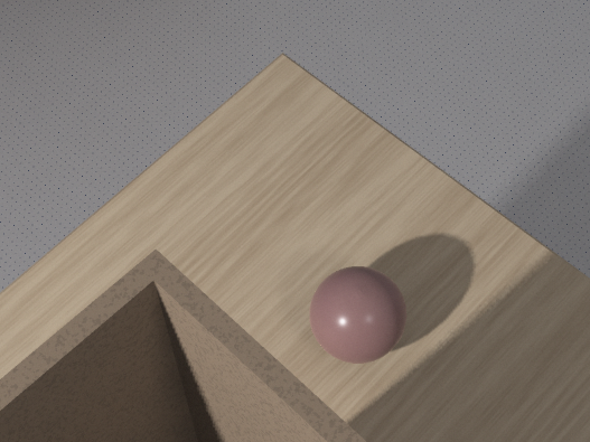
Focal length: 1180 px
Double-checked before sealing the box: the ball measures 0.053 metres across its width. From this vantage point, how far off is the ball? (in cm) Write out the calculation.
Actual size = 5.3 cm (given)
Opposite edges: (310, 314), (405, 314)
Size in pixels = 405 − 310 = 95 px
Distance = focal length × actual size / size in pixels = 1180 × 5.3 / 95 = 65.8 cm
